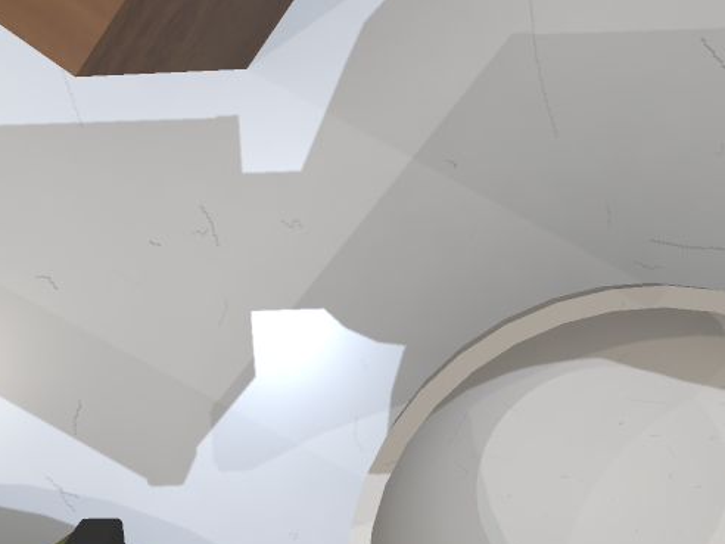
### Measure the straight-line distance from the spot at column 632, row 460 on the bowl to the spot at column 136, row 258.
3.5 inches.

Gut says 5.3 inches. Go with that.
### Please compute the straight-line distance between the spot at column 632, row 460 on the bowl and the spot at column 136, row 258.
3.5 inches.

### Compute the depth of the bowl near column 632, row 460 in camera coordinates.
5.9 inches.

